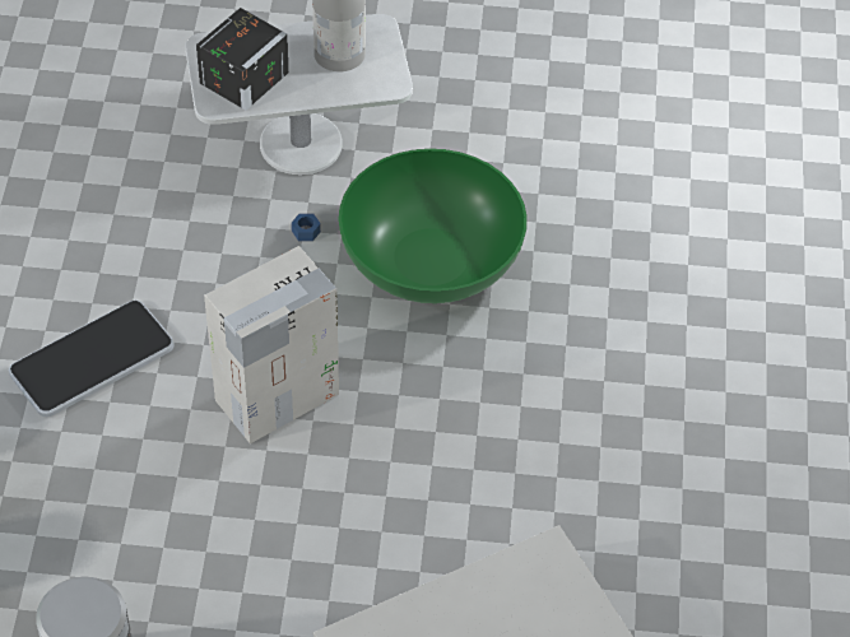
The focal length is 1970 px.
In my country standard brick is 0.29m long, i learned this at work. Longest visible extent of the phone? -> about 0.15m
